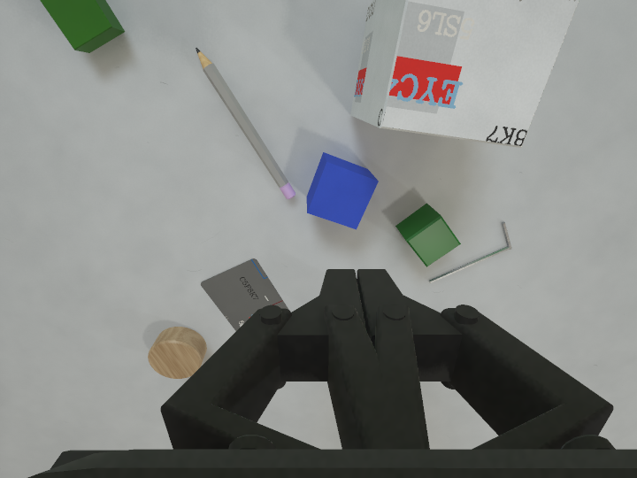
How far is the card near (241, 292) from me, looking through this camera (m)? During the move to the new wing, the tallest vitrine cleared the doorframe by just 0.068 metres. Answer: 0.268 metres
